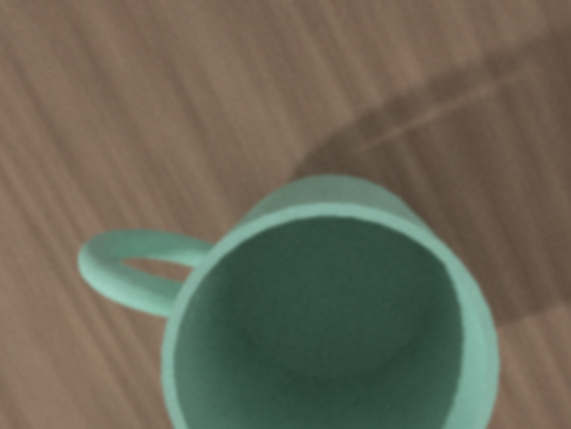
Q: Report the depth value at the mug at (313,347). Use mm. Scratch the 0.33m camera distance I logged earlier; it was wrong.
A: Roughly 298 millimetres
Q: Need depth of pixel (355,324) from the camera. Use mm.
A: Roughly 296 millimetres
